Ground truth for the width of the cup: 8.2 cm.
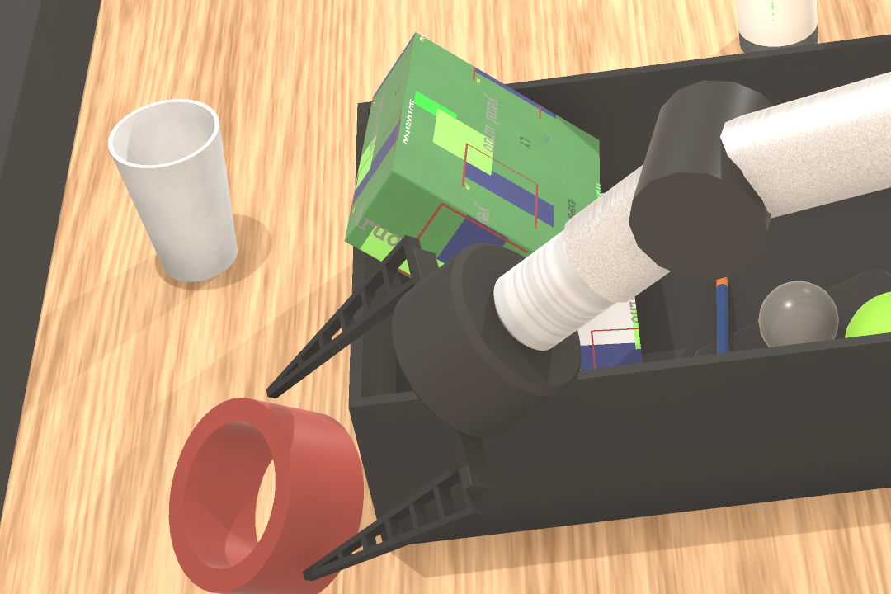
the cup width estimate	8.2 cm.
